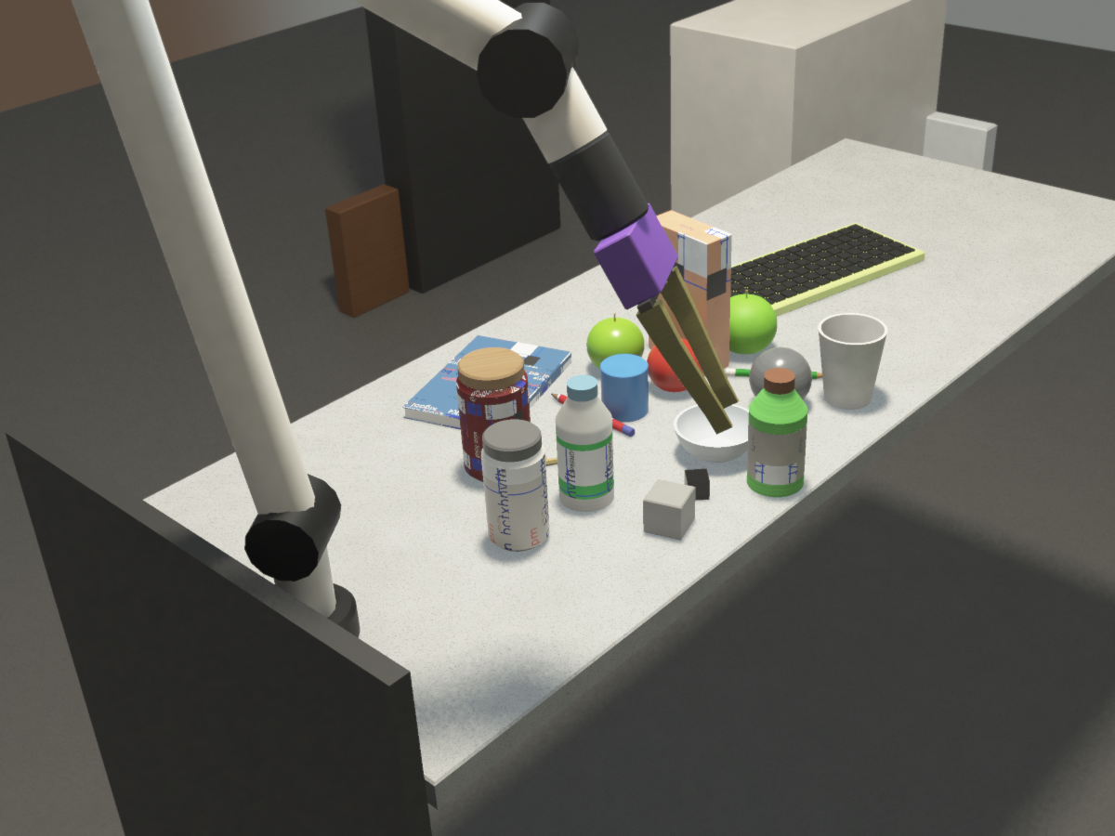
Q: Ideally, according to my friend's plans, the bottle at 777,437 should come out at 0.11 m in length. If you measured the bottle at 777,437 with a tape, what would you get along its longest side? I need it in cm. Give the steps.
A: Depth: about 136.1 cm
Edges: (775, 496), (779, 368)
Size in pixels = sqrt((779 - 775)^2 + (496 - 368)^2) = 128 px
Focal length: about 1380 px
True size = depth * size in pixels / focal length = 136.1 * 128 / 1380 = 12.6 cm
